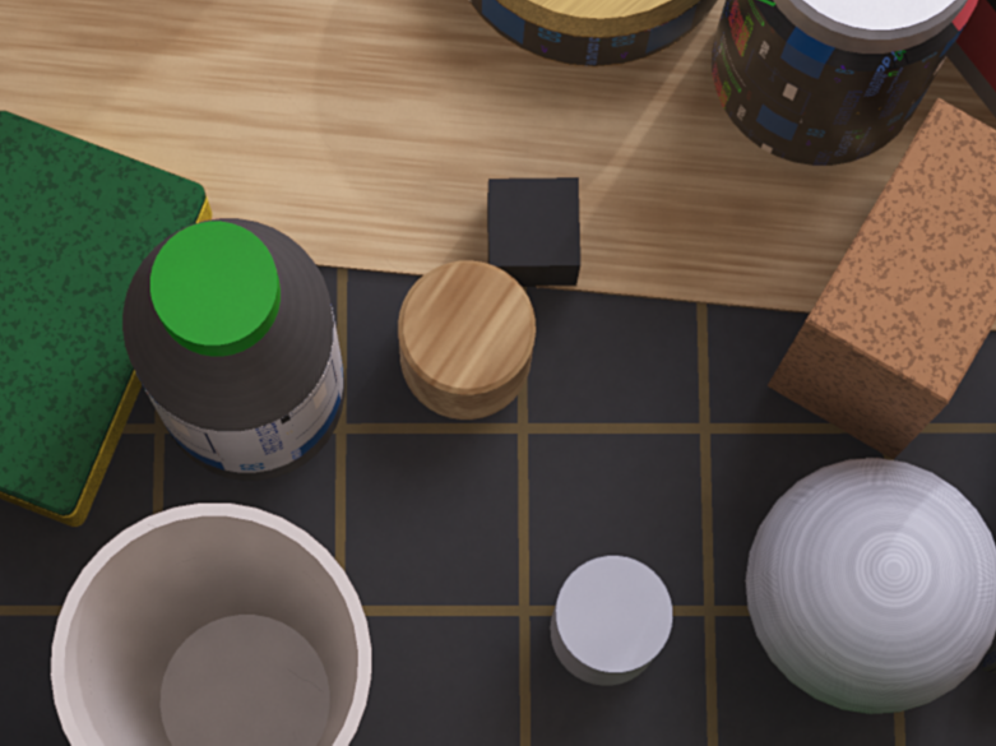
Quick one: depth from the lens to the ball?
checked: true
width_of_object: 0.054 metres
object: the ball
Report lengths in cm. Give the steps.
Real size ≈ 5.4 cm (as stated)
Opposite edges: (768, 515), (981, 657)
Size in the image = √((981 − 768)² + (657 − 515)²) = 256 px
Focal length ≈ 2700 px
Distance = focal length × real size ÷ size in the image = 2700 × 5.4 ÷ 256 = 57.0 cm
